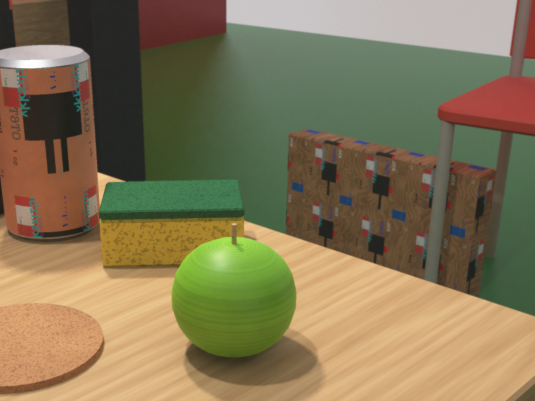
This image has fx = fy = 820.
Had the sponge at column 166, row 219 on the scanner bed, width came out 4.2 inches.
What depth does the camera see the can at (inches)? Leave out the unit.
24.9
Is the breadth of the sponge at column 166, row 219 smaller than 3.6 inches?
no
